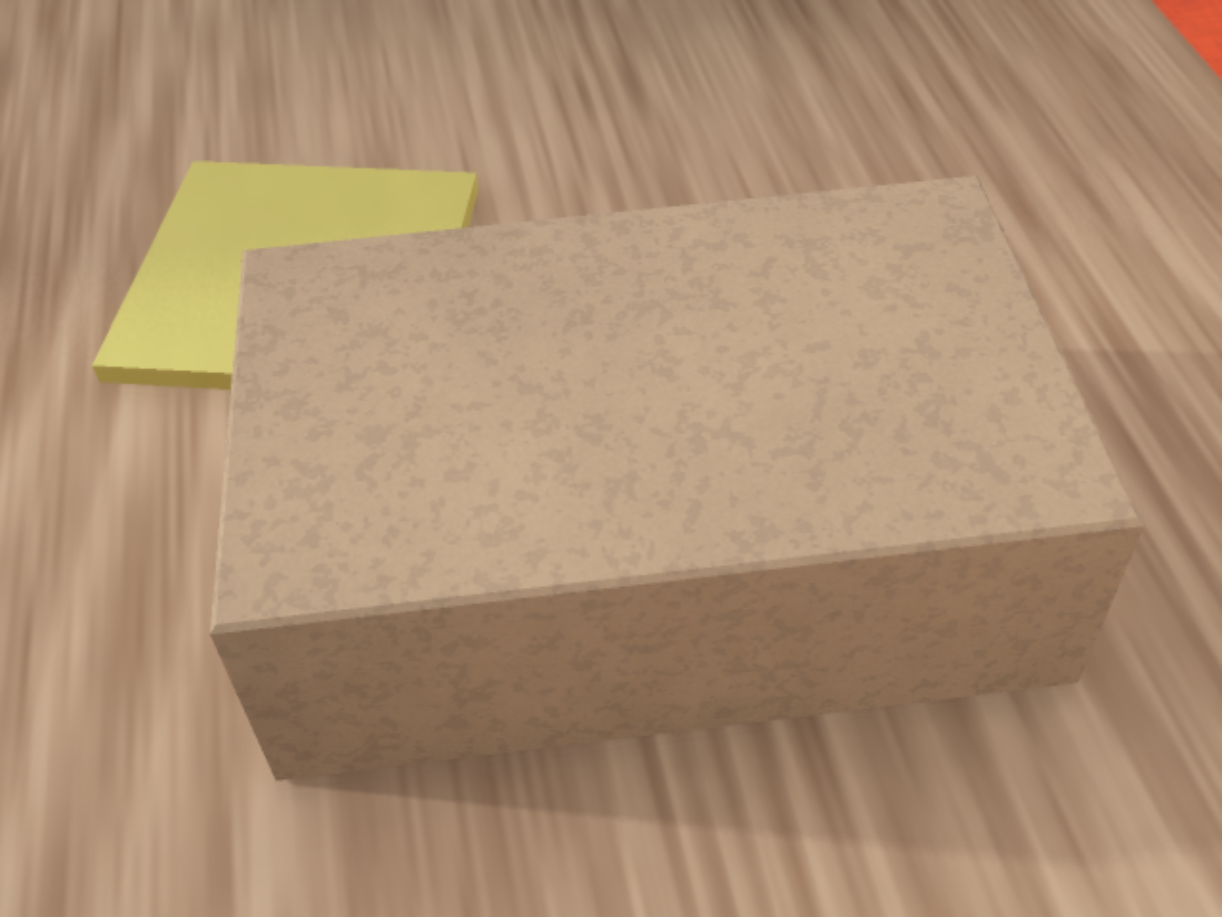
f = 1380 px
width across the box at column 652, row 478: 7.8 cm.
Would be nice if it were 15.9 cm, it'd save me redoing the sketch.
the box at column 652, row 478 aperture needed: 7.8 cm.
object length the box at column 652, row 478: 11.3 cm.
